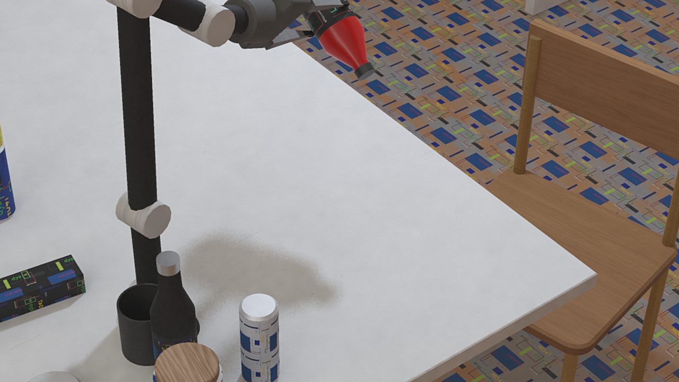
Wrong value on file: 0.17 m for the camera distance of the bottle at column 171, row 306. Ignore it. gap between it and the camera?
1.72 m
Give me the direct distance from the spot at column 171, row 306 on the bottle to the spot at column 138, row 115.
0.25 m
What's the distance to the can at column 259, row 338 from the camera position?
1.77 m
